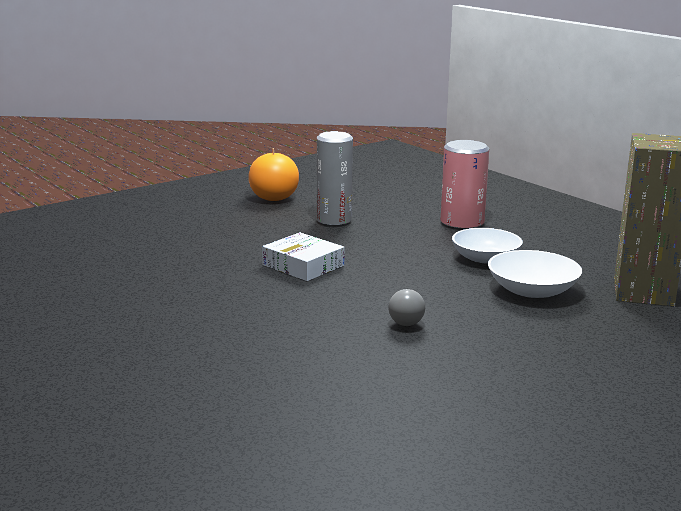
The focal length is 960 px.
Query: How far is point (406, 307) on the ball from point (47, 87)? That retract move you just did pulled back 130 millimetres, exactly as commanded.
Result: around 4374 millimetres
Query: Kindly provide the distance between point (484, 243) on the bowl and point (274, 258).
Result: around 302 millimetres
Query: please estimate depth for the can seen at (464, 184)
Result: around 1401 millimetres
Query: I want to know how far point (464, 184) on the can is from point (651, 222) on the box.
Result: around 322 millimetres
